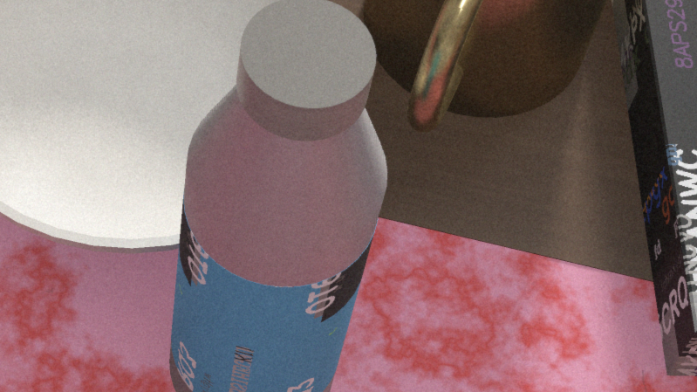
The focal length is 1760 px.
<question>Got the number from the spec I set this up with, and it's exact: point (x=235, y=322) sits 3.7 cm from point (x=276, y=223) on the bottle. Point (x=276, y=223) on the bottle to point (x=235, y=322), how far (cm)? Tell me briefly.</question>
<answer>That's given as 3.7 cm.</answer>
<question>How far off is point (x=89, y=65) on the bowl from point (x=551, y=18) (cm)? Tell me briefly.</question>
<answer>I get 11.2 cm.</answer>
